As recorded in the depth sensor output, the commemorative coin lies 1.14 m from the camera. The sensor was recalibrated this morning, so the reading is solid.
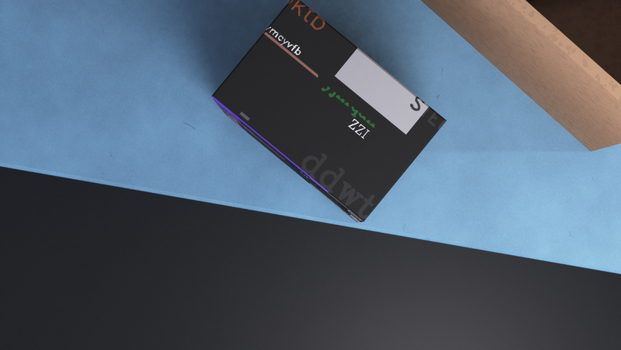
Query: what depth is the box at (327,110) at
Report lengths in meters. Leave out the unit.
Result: 0.99
